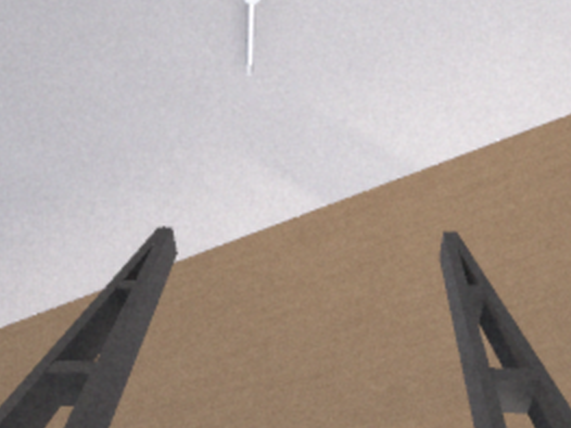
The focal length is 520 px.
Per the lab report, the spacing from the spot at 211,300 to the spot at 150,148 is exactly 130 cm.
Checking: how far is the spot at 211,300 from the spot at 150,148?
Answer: 130 cm.
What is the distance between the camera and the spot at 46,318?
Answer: 174.8 cm.
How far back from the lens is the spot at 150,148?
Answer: 40.2 cm.
